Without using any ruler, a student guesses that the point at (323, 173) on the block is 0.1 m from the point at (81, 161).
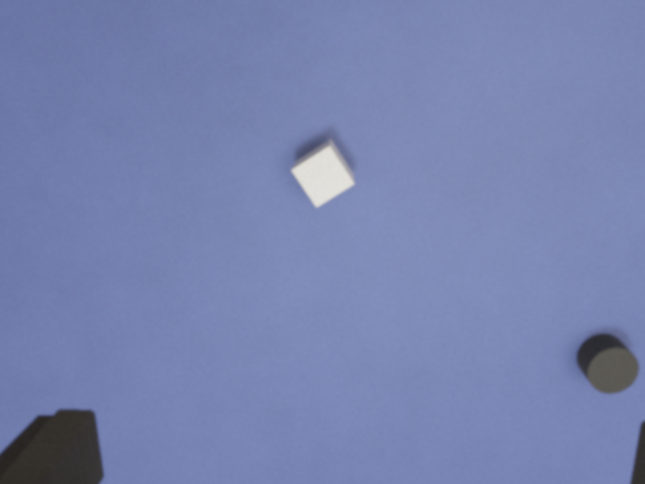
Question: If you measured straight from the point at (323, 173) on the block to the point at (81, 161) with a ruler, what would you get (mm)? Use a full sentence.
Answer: The point at (323, 173) on the block and the point at (81, 161) are 169 mm apart.

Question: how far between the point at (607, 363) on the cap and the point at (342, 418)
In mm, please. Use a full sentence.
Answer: The distance from the point at (607, 363) on the cap to the point at (342, 418) is 204 mm.

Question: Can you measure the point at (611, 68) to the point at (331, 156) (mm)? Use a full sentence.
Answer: The straight-line distance between the point at (611, 68) and the point at (331, 156) is 196 mm.

